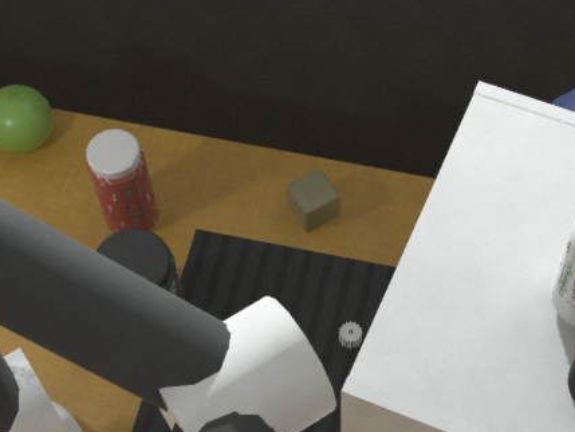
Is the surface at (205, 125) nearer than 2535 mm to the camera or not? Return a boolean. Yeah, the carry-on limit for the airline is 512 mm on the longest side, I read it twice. True.
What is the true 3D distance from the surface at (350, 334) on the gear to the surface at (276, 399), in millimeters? 401 mm.
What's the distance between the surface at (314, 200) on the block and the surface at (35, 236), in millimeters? 532 mm.
